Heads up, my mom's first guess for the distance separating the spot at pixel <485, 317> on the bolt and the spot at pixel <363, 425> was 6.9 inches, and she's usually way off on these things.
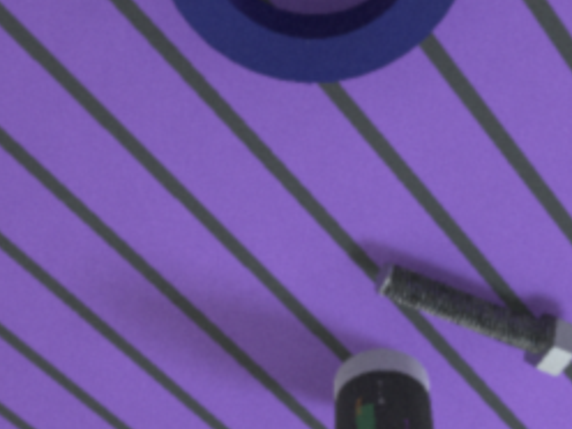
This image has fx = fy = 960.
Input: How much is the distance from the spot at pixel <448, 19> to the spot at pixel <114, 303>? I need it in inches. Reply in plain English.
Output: Straight-line distance, the spot at pixel <448, 19> to the spot at pixel <114, 303>: 8 inches.
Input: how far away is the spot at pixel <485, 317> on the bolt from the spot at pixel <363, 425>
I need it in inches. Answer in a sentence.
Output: Going straight from the spot at pixel <485, 317> on the bolt to the spot at pixel <363, 425> covers 2.9 inches.
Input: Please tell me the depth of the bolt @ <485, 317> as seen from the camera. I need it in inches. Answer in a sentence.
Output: The camera is separated from the bolt @ <485, 317> by 16.9 inches.
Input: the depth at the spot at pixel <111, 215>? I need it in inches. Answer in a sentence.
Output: The depth at the spot at pixel <111, 215> is 16.8 inches.
